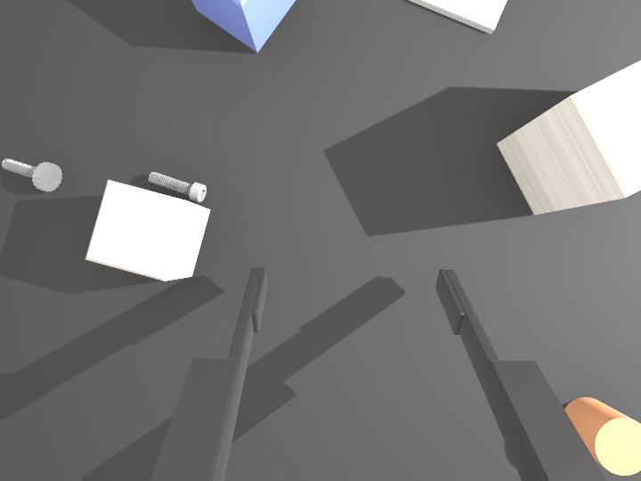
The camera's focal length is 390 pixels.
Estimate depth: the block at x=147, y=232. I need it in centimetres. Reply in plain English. It's 16.3 cm away.
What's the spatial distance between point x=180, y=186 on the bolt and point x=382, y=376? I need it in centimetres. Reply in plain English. Straight line: 13.9 cm.
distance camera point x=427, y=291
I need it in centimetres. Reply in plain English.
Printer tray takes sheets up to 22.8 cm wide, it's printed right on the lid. I'd estimate 19.6 cm.
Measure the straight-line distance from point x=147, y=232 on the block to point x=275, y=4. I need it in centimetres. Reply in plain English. Roughly 12.4 cm in a straight line.
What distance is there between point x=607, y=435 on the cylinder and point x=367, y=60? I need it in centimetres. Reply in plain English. About 20.8 cm, straight-line.
